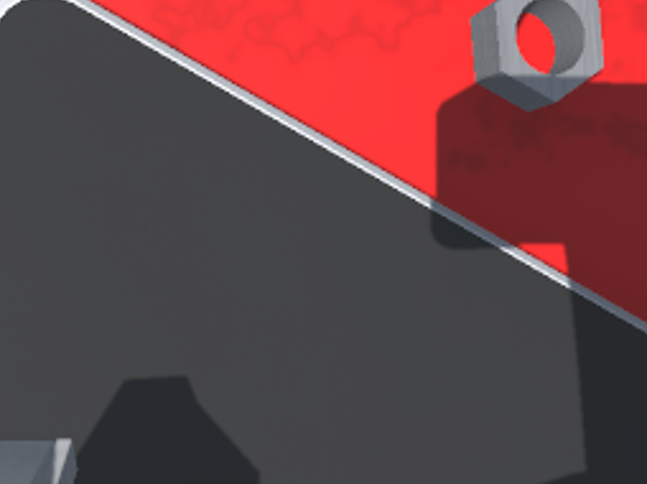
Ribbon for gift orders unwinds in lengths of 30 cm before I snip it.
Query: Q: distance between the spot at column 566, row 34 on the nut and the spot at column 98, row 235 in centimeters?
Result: ~8.8 cm.
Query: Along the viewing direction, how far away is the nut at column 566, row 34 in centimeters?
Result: ~19.4 cm.
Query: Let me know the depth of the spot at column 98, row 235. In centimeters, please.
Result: ~16.5 cm.
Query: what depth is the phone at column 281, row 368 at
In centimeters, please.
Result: ~17.2 cm.
